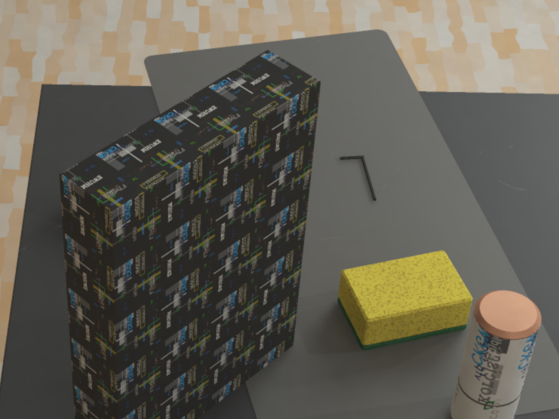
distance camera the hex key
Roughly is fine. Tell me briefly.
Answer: It's roughly 1.43 metres from the lens.
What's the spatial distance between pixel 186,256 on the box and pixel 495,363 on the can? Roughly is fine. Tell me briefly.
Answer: The distance is about 0.27 metres.
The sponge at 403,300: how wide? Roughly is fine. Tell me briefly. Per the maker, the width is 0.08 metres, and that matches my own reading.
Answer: It's 0.08 metres.
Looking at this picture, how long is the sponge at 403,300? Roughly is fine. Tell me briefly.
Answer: 0.12 metres.
